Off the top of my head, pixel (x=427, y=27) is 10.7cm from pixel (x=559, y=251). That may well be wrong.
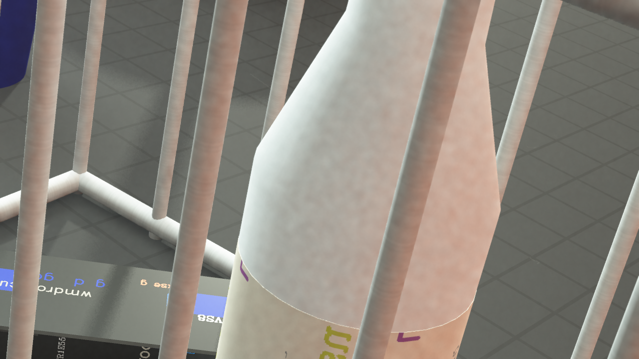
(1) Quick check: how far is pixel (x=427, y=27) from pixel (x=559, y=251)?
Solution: 32.9cm.
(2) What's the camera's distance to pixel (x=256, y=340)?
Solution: 28.4cm.
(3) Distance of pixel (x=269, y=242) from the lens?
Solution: 27.3cm.
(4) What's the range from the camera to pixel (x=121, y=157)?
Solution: 55.9cm.
